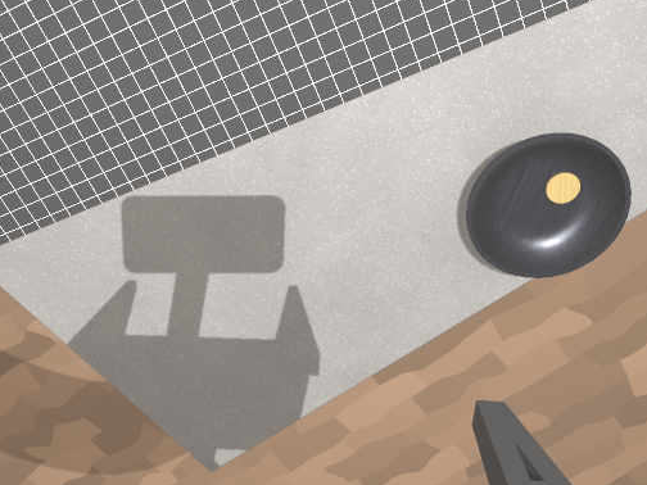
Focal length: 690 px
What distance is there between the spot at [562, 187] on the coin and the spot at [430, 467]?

Roughly 124.3 cm.

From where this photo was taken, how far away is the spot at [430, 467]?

Estimated at 154.7 cm.

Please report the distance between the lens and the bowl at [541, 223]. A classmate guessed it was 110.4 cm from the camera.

The camera is 43.9 cm from the bowl at [541, 223].

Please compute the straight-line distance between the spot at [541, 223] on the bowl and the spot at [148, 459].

Roughly 132 cm in a straight line.

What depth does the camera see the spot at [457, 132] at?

41.5 cm from the camera.

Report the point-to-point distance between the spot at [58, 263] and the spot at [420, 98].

roughly 26 cm

